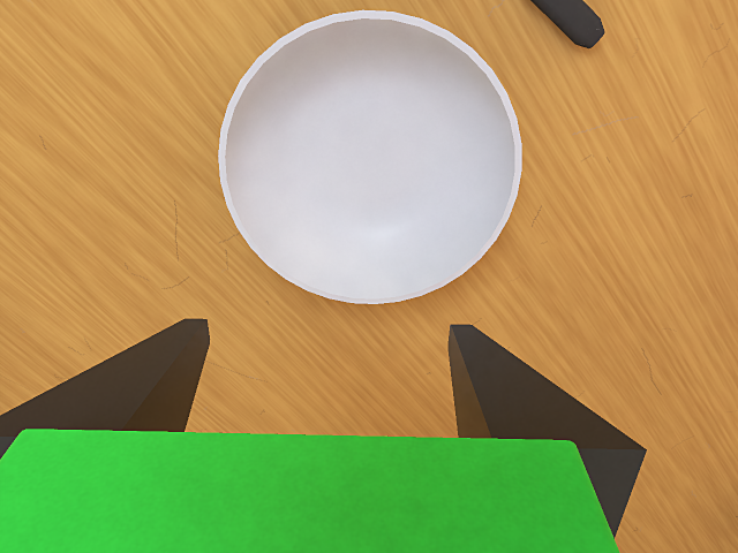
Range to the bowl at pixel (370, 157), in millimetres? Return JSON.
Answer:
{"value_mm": 287}
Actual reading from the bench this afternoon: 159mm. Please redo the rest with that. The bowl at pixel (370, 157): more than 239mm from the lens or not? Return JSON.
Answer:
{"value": false}
